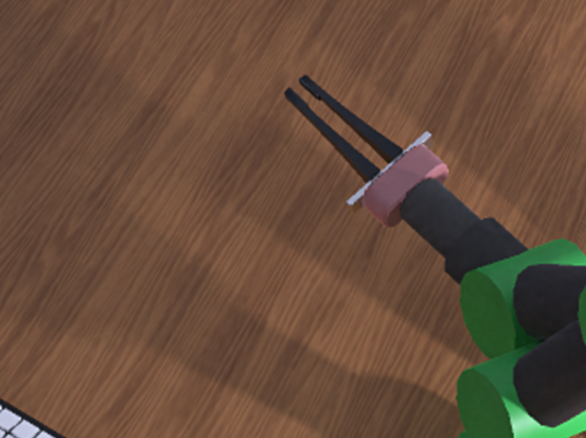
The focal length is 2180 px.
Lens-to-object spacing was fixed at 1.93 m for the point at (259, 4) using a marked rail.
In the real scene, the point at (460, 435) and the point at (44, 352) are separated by 0.31 m, point to point.
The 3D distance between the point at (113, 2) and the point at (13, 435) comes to 0.5 m.
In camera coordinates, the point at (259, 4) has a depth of 1.93 m.
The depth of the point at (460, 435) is 1.56 m.
